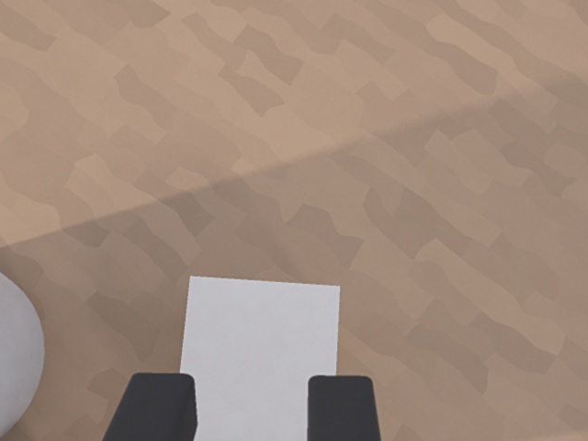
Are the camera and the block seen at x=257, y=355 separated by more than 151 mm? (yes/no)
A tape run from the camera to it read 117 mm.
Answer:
no
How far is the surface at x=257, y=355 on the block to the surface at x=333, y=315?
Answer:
16 mm
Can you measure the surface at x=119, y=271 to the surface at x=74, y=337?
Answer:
19 mm
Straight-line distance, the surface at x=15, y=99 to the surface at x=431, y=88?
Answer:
113 mm
